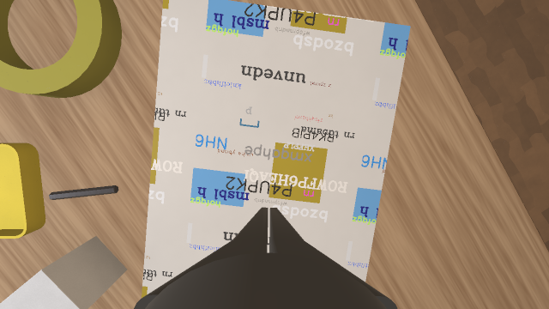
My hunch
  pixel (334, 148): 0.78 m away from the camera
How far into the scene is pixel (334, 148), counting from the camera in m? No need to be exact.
0.22 m

